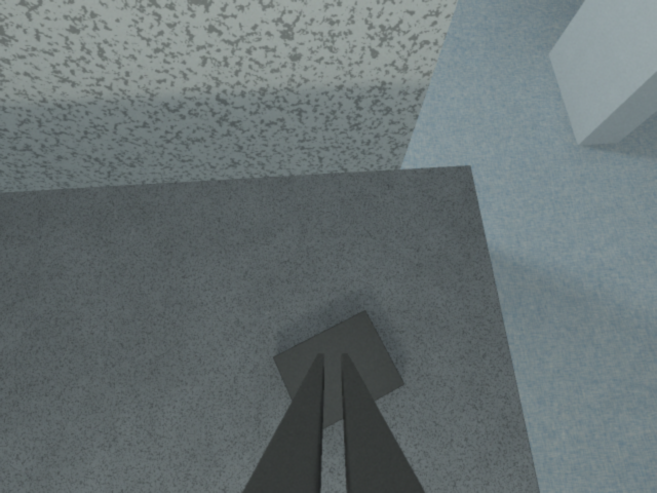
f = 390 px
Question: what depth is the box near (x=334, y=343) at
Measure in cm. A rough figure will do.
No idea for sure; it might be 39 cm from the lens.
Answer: 44

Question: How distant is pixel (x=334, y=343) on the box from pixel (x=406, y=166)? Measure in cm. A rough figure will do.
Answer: 102

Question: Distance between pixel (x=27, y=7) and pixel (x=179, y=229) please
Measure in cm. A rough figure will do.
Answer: 39

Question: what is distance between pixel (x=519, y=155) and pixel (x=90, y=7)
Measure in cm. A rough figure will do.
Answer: 130

